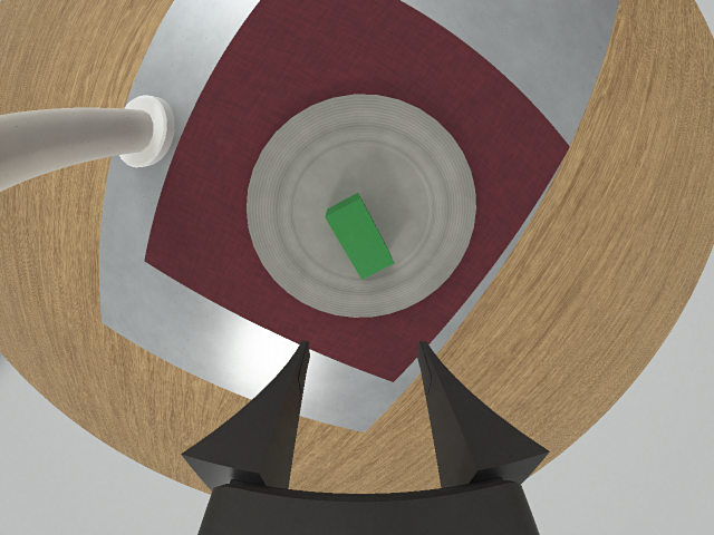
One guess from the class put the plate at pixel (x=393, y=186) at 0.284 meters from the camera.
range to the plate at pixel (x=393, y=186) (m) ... 0.295
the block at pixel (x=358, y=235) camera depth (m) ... 0.276
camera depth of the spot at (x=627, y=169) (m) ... 1.118
